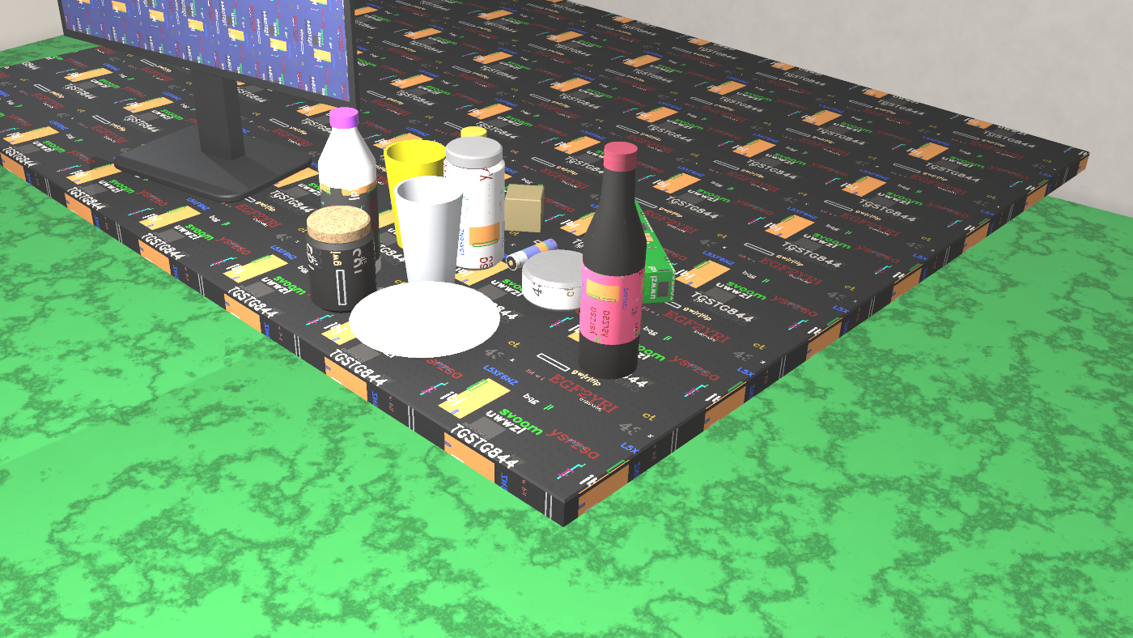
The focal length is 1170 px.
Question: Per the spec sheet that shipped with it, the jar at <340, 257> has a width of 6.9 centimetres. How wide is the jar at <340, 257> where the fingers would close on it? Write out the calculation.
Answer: Physical size ~ 6.9 cm (from the question)
There's nothing to calculate: the width is 6.9 cm.
